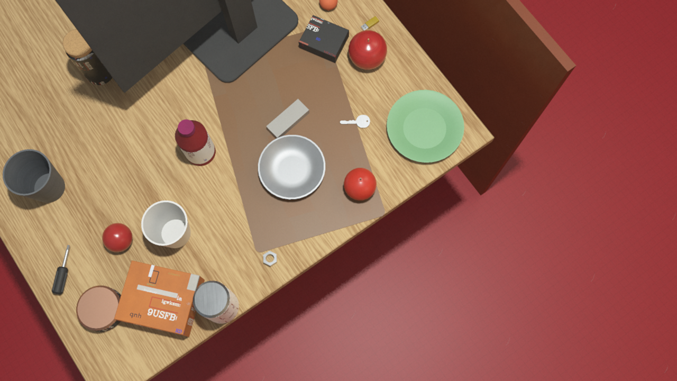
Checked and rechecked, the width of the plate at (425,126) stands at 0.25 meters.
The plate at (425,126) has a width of 0.25 meters.
